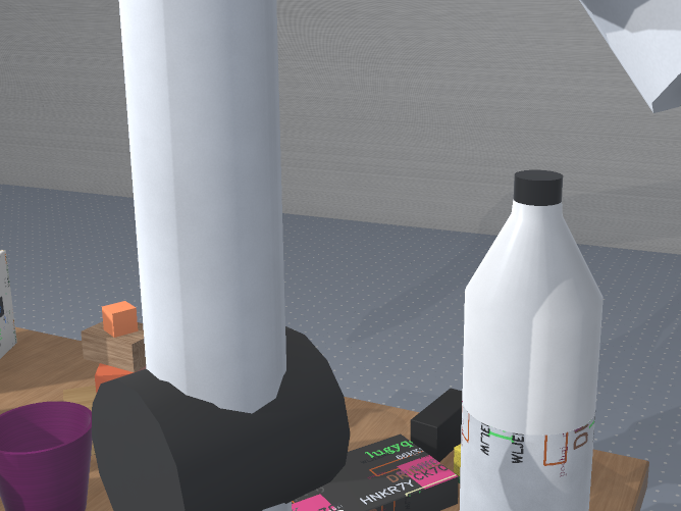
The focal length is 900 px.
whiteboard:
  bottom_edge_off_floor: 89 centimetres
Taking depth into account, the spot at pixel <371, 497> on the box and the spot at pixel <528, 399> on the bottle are 22.2 centimetres apart.
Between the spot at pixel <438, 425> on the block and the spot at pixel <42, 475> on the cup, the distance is 33.5 centimetres.
